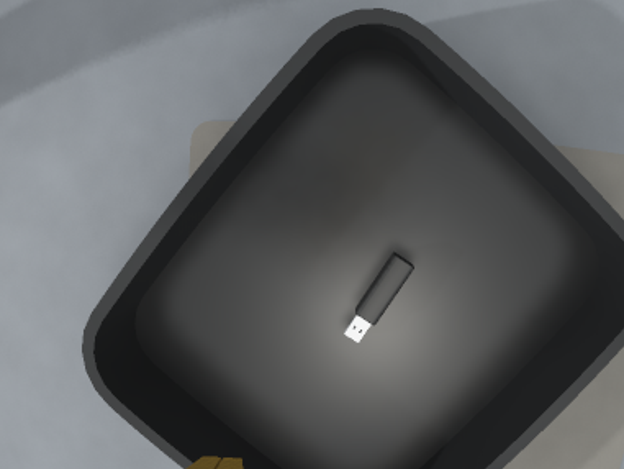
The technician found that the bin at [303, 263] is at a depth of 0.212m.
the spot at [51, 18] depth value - 0.214m.
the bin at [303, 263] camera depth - 0.212m.
